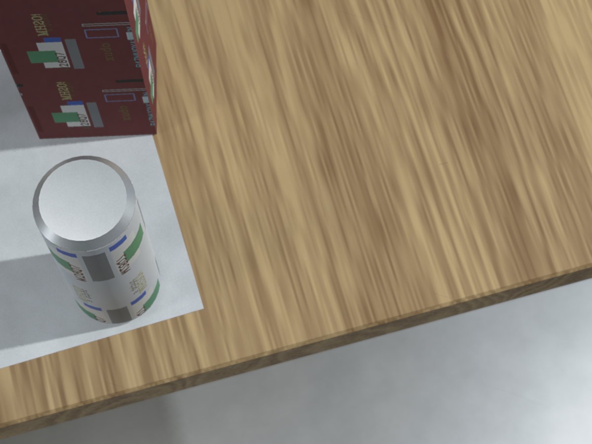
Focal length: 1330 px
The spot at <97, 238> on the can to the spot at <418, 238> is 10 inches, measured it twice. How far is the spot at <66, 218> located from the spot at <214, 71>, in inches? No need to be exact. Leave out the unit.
10
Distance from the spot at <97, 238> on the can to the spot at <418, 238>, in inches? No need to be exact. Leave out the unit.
10
